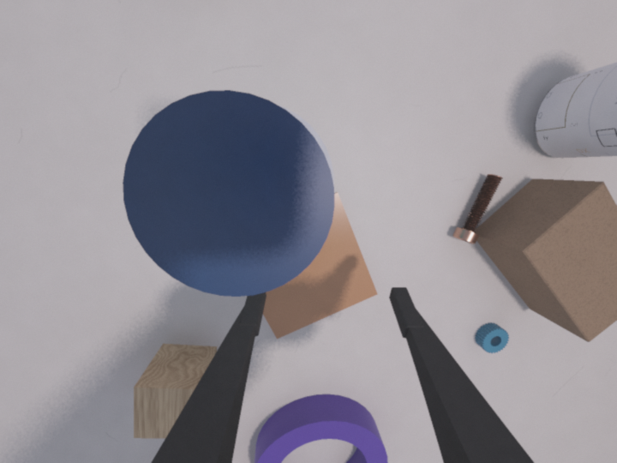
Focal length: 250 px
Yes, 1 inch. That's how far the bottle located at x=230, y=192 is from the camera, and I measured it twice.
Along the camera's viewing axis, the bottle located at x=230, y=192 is 1 inch out.
